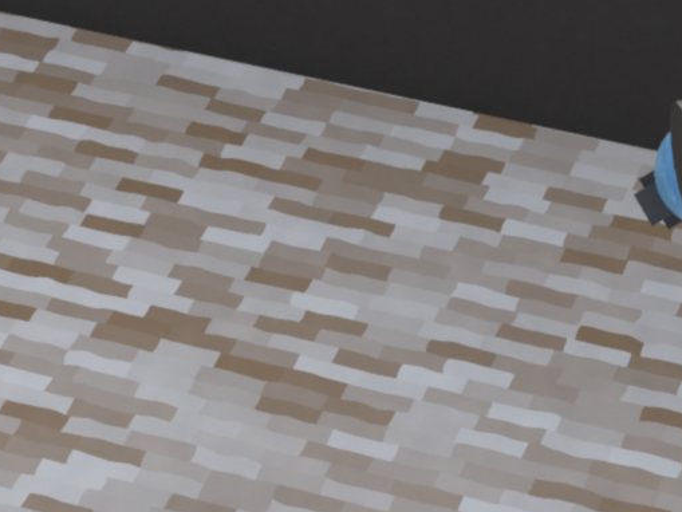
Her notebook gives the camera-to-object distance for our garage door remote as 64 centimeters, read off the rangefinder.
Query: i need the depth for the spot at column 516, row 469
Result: Close to 172 centimeters.
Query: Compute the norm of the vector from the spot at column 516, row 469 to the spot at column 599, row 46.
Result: Roughly 30 centimeters.
